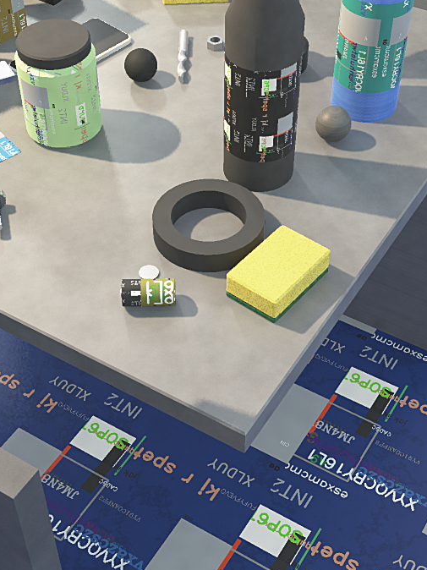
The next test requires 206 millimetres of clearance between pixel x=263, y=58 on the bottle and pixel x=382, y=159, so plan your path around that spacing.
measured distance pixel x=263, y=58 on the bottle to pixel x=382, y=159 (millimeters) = 222
